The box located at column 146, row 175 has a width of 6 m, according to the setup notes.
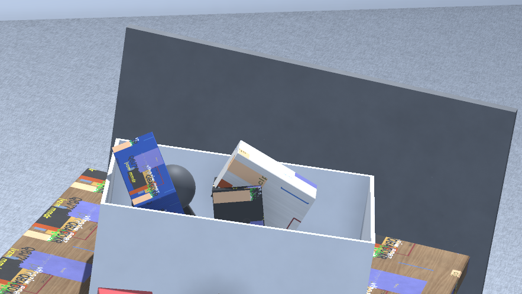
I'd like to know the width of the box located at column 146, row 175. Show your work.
6 m can't be right, so I'll go by the picture.
Depth ~ 374.4 cm
Endpoints: (127, 188), (168, 172)
Size in pixels = sqrt((168 - 127)**2 + (188 - 172)**2) = 44 px
Focal length ~ 2700 px
Real size = depth * size in pixels / focal length = 374.4 * 44 / 2700 = 6.1 cm
